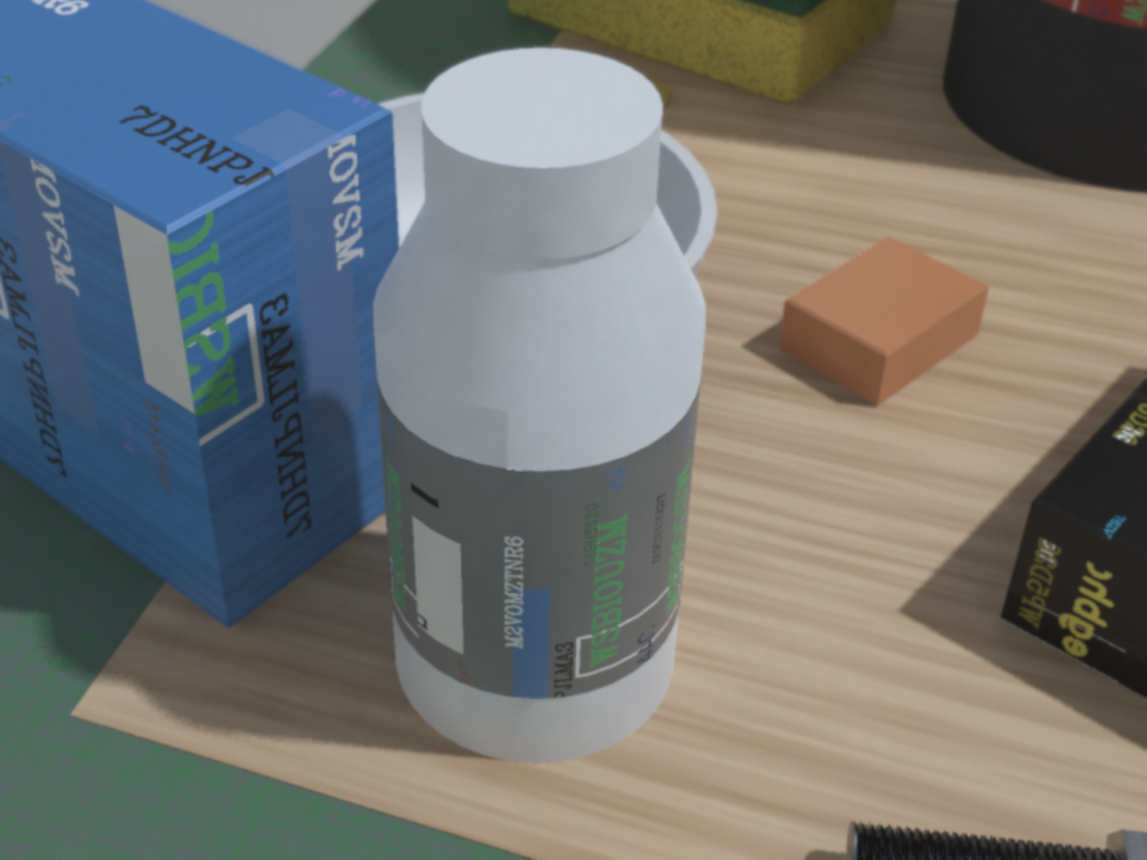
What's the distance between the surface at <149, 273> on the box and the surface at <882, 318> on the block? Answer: 15 centimetres.
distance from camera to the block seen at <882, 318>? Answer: 31.1 centimetres.
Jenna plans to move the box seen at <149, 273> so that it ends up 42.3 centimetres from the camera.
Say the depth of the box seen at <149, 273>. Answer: 22.7 centimetres.
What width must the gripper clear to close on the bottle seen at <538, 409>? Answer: 4.3 centimetres.
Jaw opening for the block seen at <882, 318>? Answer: 3.6 centimetres.
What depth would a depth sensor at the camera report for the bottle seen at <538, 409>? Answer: 20.2 centimetres.
